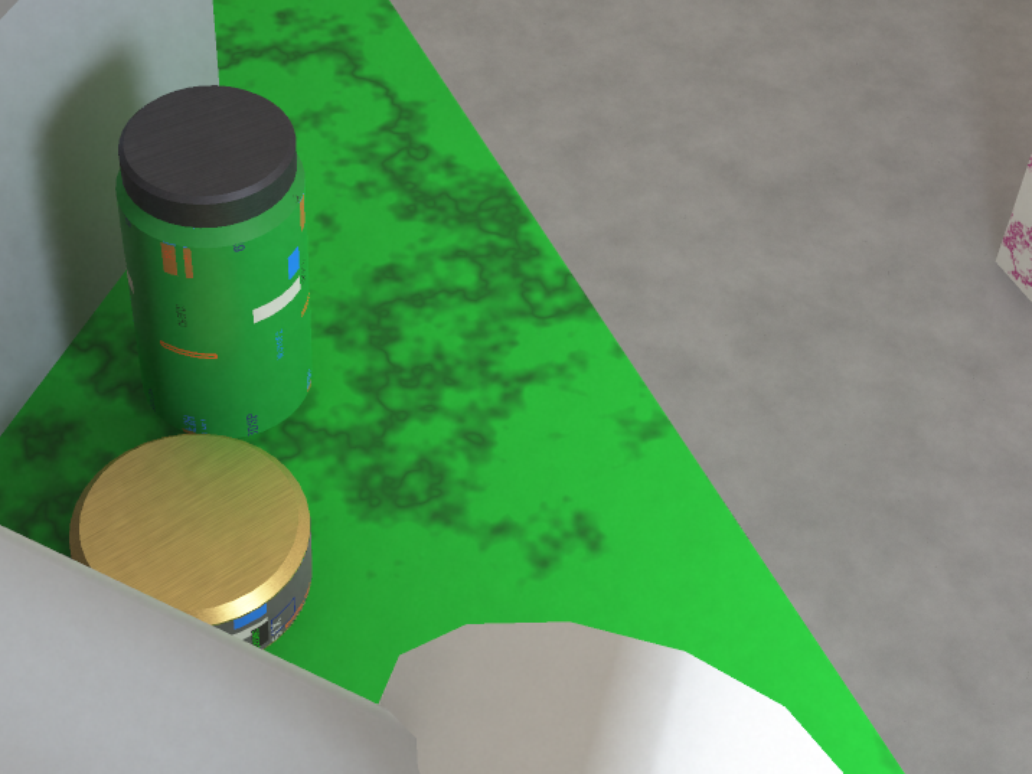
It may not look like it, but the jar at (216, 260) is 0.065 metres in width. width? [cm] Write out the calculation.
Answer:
Actual span = 6.5 cm (from the question)
There's nothing to calculate: the width is 6.5 cm.
